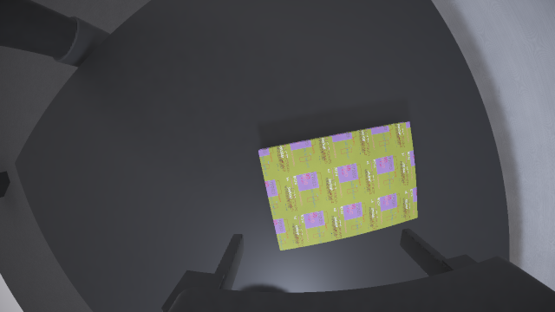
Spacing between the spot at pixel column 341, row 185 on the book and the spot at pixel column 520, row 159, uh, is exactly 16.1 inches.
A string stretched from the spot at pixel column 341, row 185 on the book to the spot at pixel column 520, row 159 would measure 16.1 inches.
